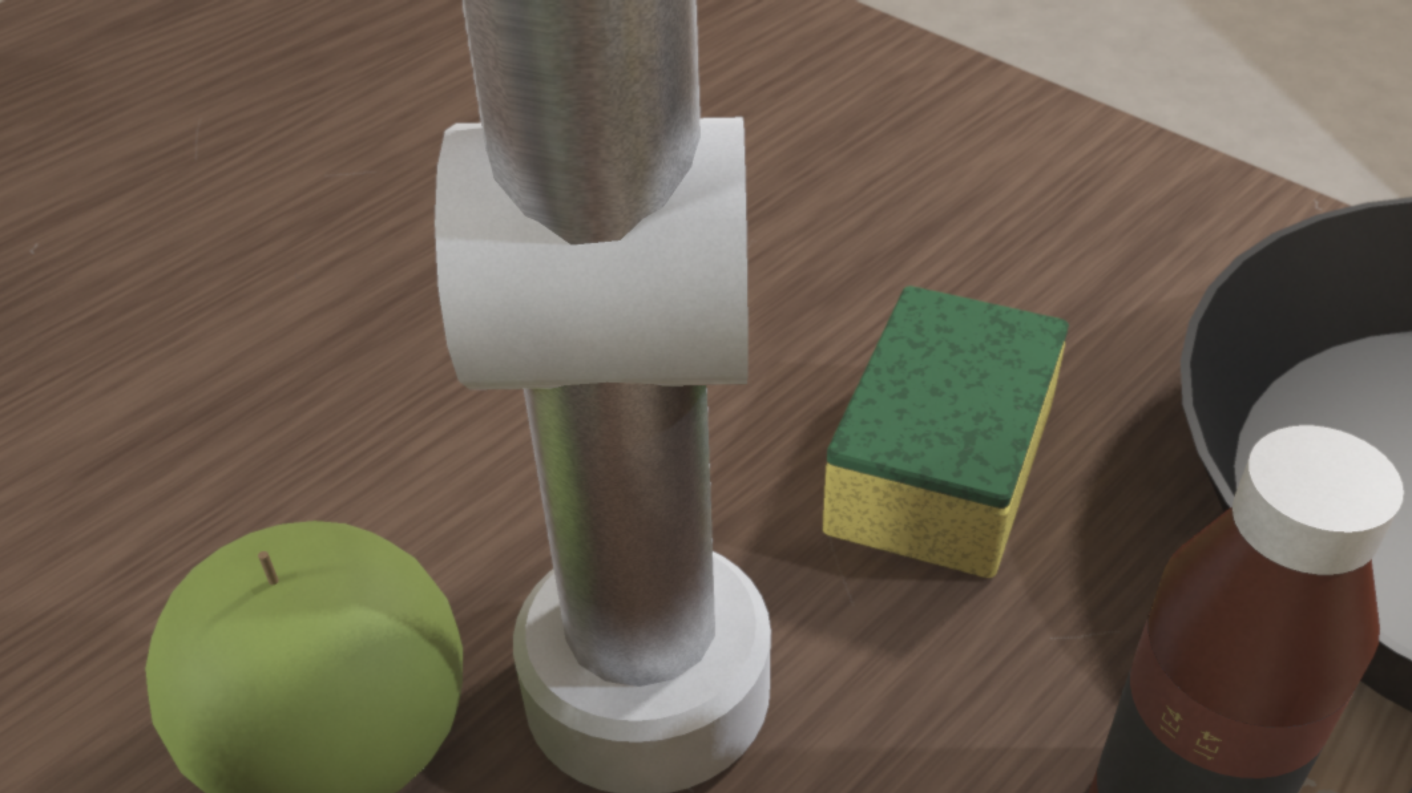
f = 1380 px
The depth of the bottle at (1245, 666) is 29.6 centimetres.
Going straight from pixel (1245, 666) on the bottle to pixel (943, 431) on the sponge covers 15.3 centimetres.
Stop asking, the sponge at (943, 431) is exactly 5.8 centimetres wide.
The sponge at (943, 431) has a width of 5.8 centimetres.
